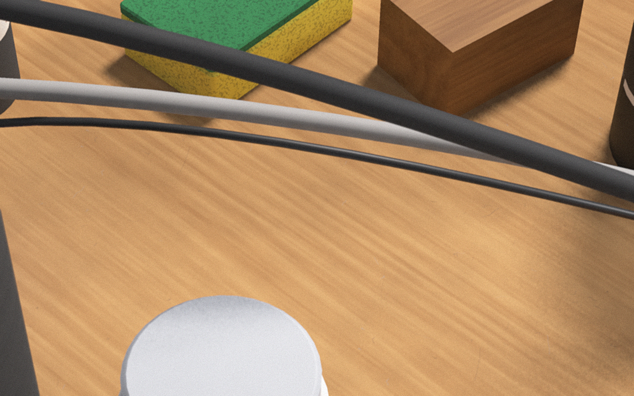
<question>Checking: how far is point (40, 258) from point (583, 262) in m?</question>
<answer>0.235 meters.</answer>
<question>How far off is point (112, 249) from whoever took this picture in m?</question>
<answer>0.662 meters.</answer>
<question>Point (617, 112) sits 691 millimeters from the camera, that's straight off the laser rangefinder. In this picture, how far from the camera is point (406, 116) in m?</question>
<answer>0.473 meters.</answer>
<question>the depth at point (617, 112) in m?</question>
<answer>0.691 meters.</answer>
